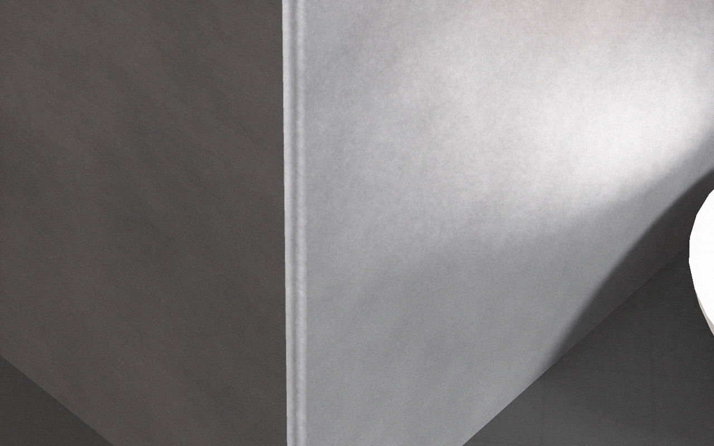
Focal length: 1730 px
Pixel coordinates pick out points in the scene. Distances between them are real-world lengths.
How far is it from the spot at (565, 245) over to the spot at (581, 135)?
0.045 meters.

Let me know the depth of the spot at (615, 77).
0.504 meters.

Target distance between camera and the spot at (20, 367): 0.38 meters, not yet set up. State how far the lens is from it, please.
0.57 meters.

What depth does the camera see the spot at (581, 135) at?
0.506 meters.

